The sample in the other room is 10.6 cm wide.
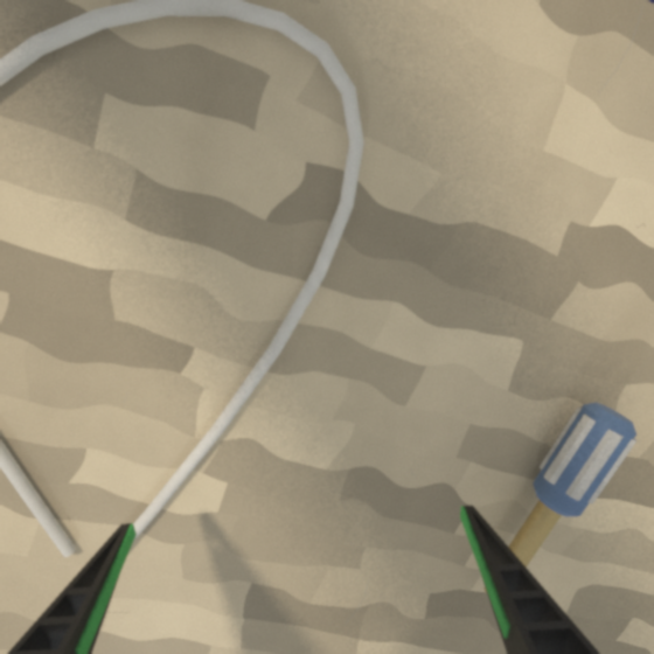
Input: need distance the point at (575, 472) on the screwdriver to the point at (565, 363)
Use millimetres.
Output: approx. 42 mm
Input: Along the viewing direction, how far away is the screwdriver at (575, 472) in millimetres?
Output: approx. 177 mm
